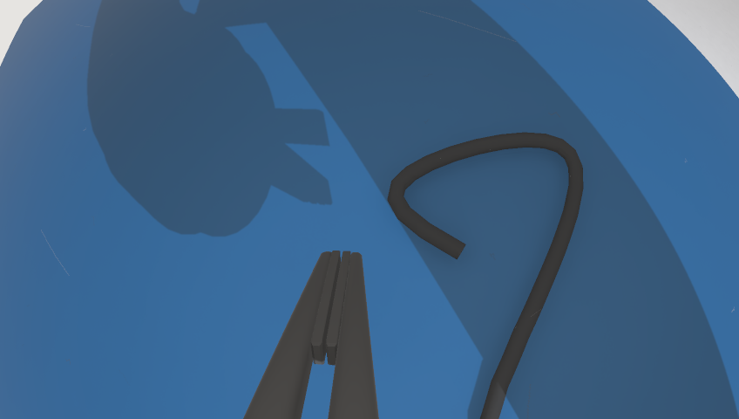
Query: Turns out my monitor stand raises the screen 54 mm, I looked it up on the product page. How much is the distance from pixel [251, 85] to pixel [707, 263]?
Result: 225 mm
